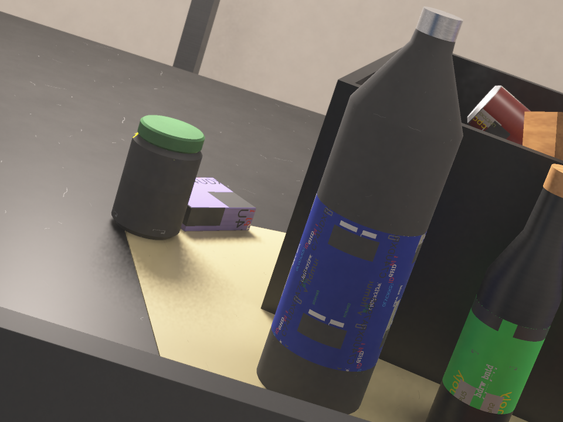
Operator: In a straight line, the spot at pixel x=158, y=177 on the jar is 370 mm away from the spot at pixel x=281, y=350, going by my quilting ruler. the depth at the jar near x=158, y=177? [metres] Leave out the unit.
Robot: 1.455
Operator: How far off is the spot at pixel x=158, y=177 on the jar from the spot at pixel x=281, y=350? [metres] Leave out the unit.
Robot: 0.37
